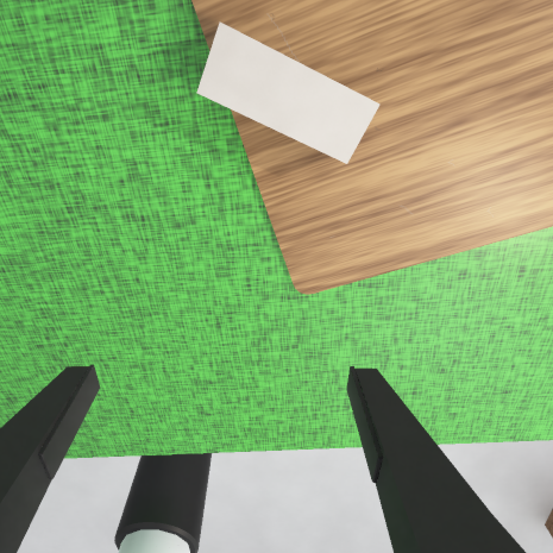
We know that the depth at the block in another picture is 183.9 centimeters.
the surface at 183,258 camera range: 24.3 centimeters
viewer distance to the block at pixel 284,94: 17.3 centimeters
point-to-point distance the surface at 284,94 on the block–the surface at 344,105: 2.9 centimeters
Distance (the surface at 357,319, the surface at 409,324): 3.9 centimeters
